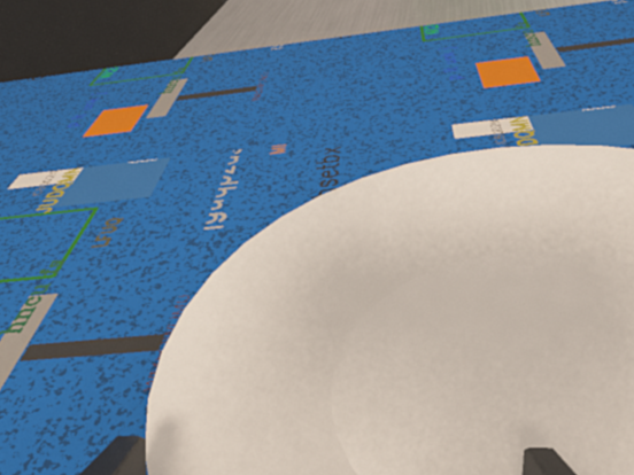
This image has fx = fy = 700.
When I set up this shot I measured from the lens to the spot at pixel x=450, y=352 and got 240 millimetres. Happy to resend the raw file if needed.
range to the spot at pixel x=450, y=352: 240 millimetres
